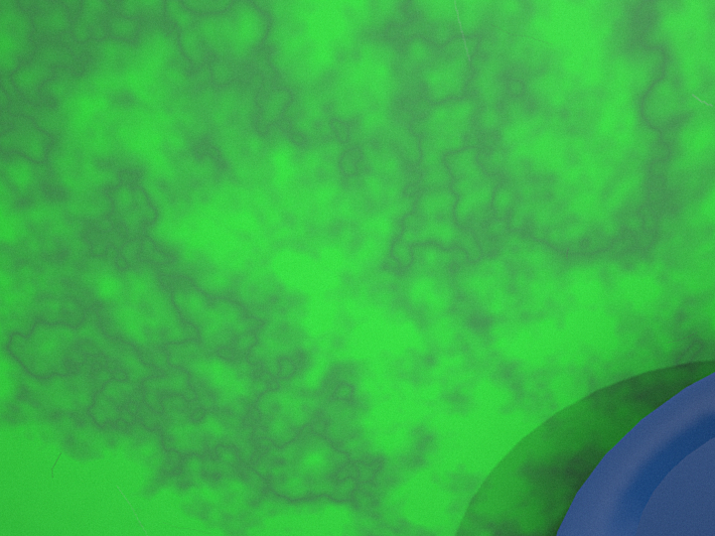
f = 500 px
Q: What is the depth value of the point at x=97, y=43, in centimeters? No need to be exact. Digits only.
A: 14
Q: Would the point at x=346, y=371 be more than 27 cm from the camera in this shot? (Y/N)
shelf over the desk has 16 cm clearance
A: N
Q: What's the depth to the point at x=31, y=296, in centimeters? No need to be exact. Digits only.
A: 16
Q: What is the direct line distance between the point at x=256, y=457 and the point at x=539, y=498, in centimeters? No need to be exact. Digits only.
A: 10
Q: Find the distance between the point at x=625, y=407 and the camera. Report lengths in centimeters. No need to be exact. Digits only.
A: 17
